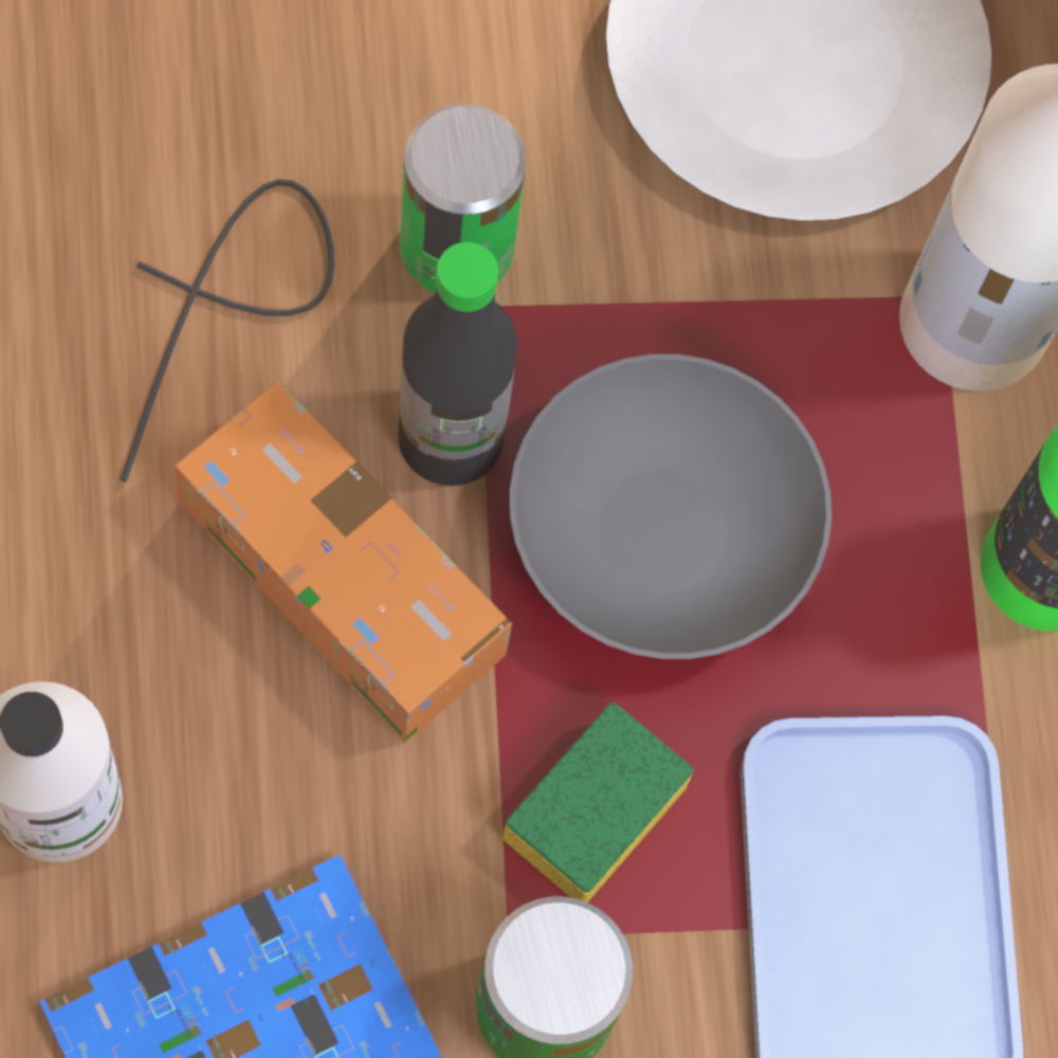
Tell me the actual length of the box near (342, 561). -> 0.19 meters
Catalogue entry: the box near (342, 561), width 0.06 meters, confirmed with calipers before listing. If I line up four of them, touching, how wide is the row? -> 0.24 meters
